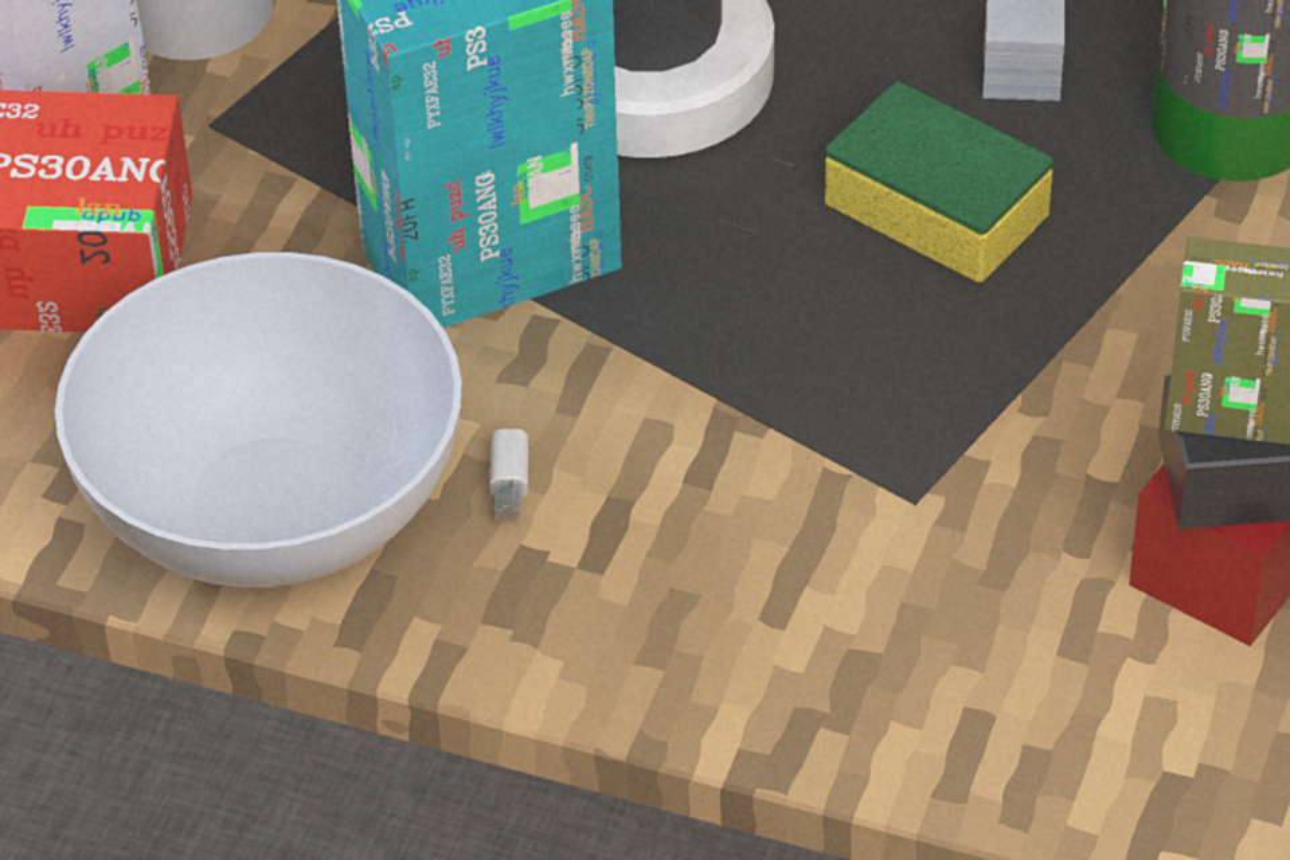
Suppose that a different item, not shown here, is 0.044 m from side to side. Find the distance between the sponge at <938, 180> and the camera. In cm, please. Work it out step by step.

Actual span ≈ 6.6 cm
Edge pixels: (906, 244), (969, 118)
Span in pixels = √((969 − 906)² + (244 − 118)²) = 141 px
Focal length ≈ 4030 px
Depth = focal length × actual span / span in pixels = 4030 × 6.6 / 141 = 188.6 cm
